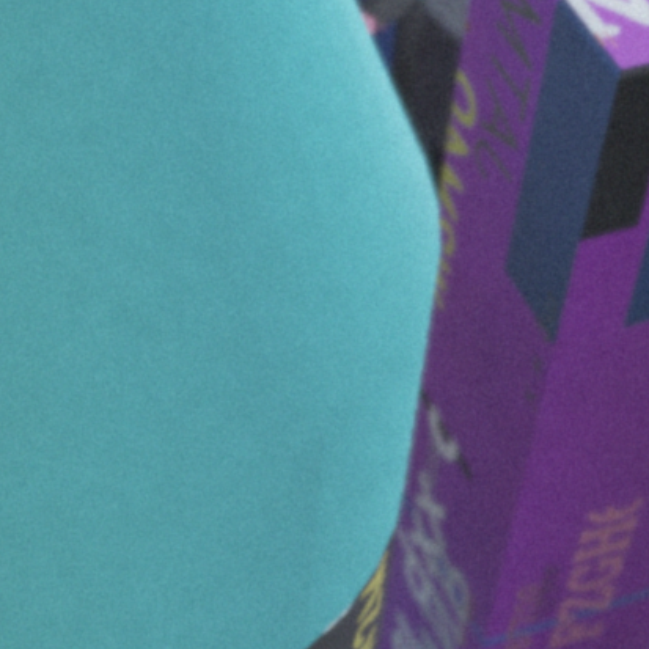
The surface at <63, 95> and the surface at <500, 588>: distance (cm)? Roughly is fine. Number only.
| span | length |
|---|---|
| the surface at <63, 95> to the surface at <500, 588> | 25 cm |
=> 25
